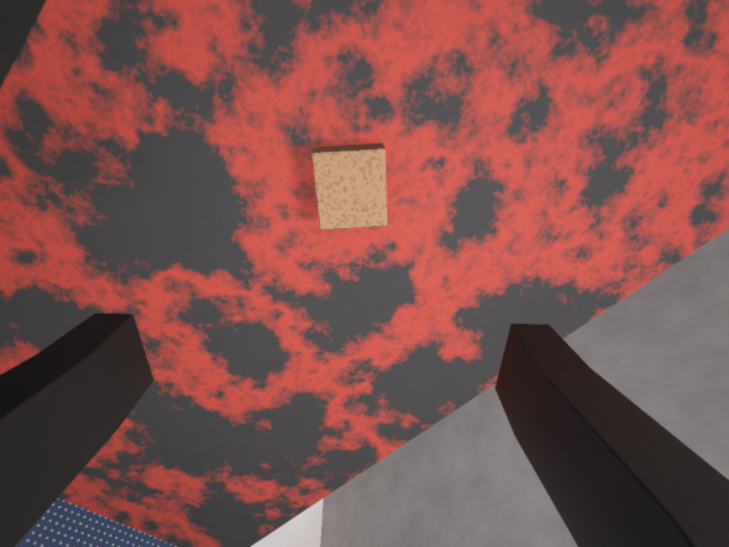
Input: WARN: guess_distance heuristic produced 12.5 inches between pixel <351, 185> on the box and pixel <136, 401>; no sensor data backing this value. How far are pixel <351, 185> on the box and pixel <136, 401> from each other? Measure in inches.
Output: 8.9 inches
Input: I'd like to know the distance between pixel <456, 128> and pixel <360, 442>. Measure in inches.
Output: 15.3 inches
